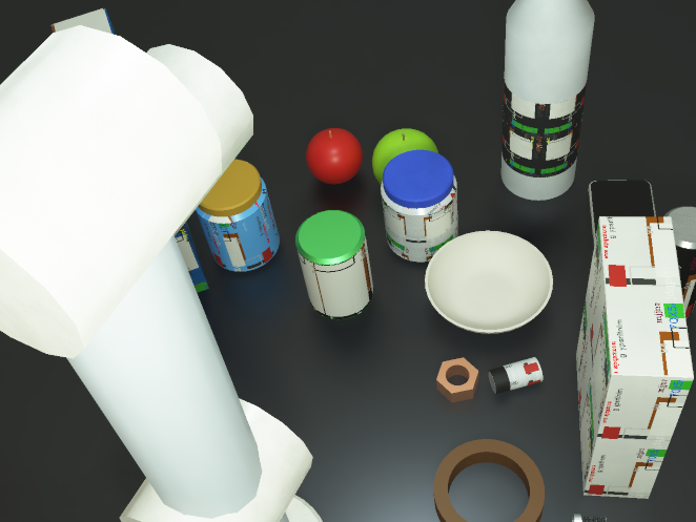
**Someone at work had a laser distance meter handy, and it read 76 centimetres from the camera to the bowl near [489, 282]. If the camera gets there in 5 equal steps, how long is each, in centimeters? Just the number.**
15.2

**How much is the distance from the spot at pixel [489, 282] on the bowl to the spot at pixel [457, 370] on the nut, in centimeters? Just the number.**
9.2

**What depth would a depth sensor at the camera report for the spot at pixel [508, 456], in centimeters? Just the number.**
64.7

